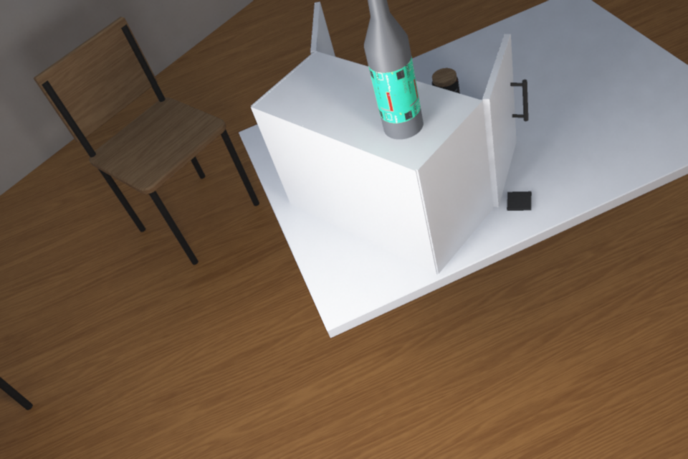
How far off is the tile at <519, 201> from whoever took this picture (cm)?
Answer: It's roughly 147.7 centimetres from the lens.
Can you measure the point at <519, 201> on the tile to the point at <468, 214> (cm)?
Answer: Around 14.7 centimetres.
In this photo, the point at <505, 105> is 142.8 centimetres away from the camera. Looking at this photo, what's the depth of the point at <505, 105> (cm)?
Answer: The depth is 142.8 centimetres.
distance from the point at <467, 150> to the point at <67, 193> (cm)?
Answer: Straight line: 261.7 centimetres.
